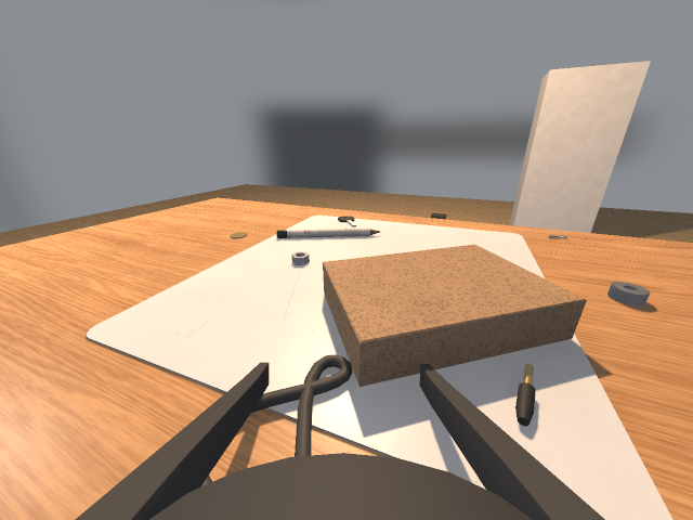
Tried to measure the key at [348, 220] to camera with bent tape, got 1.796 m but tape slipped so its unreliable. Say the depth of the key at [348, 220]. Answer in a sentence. The camera is separated from the key at [348, 220] by 0.436 m.
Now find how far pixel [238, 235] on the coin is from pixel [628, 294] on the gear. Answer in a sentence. The straight-line distance between pixel [628, 294] on the gear and pixel [238, 235] on the coin is 0.404 m.
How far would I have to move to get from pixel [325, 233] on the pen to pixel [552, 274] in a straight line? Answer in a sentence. The Euclidean distance from pixel [325, 233] on the pen to pixel [552, 274] measures 0.25 m.
